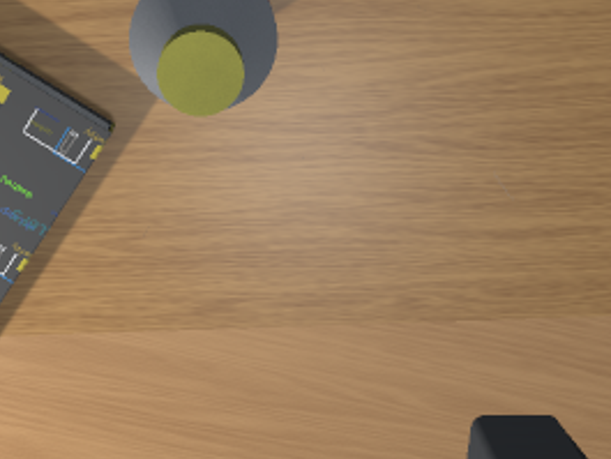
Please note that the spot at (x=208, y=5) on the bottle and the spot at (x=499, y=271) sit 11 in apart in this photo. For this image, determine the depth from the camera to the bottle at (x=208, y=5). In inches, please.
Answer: 11.9 in
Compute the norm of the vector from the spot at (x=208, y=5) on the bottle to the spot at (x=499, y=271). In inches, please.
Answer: 11 in
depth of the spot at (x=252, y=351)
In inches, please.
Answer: 20.8 in
